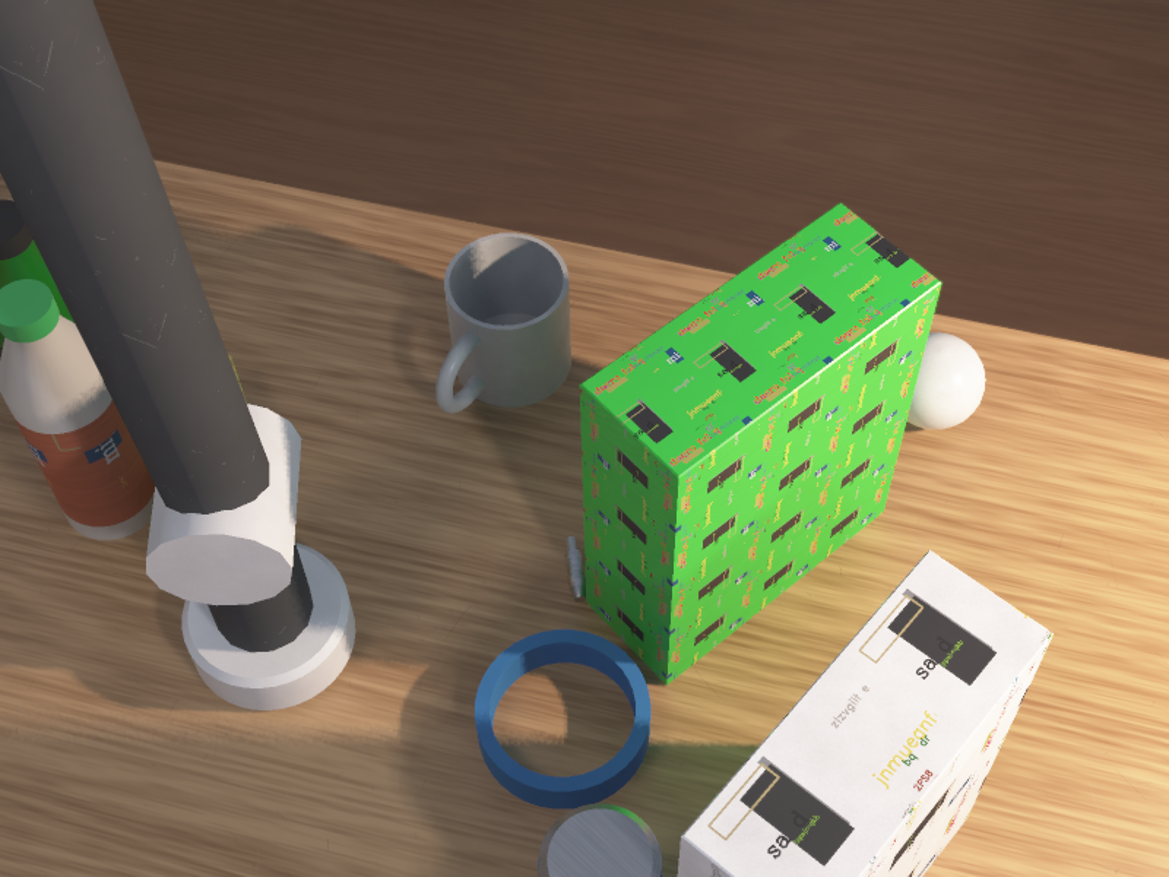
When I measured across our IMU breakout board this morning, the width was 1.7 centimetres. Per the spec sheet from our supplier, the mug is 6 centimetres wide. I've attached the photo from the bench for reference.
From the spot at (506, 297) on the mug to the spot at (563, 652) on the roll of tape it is 21 centimetres.
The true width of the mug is 6 centimetres.
